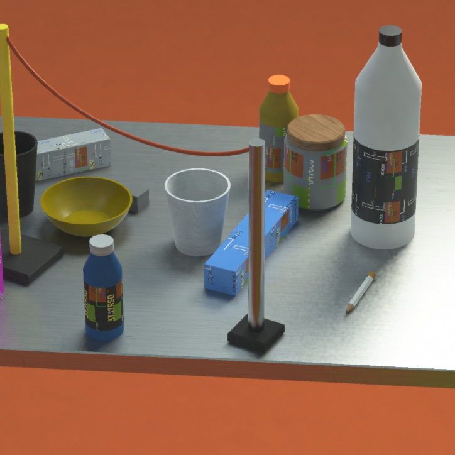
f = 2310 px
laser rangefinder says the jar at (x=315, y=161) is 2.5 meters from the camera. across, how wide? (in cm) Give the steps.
Distance from the camera = 250.0 cm (as stated)
Edge pixels: (284, 161), (346, 163)
Span in the image = √((346 - 284)² + (163 - 161)²) = 62 px
Physical span = distance from the camera × span in the image / focal length = 250.0 × 62 / 2310 = 6.7 cm
